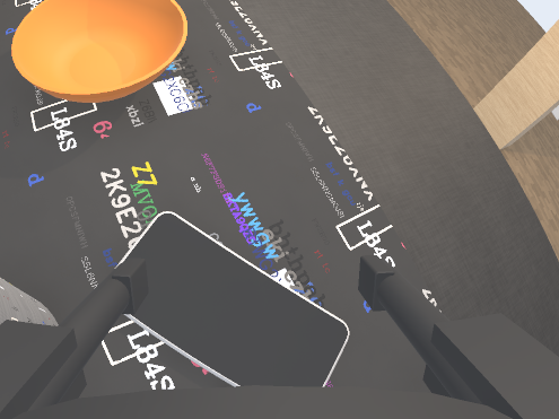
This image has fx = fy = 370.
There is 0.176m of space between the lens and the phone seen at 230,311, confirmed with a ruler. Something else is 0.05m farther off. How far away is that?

0.226m

